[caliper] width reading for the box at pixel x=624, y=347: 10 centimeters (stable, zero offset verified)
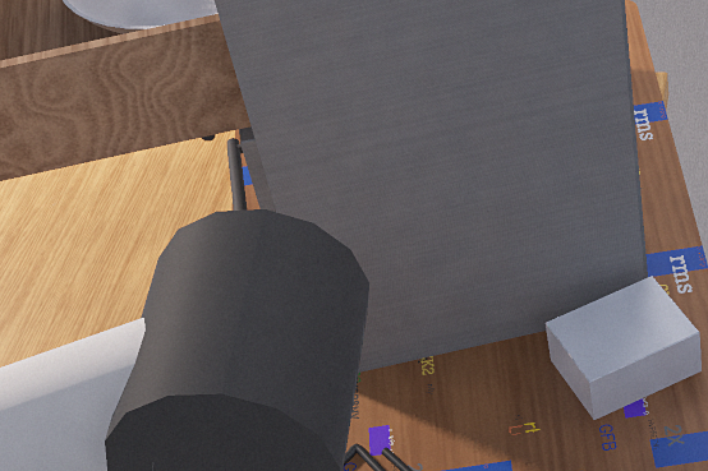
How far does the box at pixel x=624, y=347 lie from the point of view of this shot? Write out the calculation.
Physical span = 10.0 cm, as given
Edges: (562, 375), (686, 318)
Apparent span = sqrt((686 - 562)^2 + (375 - 318)^2) = 136 px
Focal length ≈ 1630 px
Depth = focal length * physical span / apparent span = 1630 * 10.0 / 136 = 119.9 cm
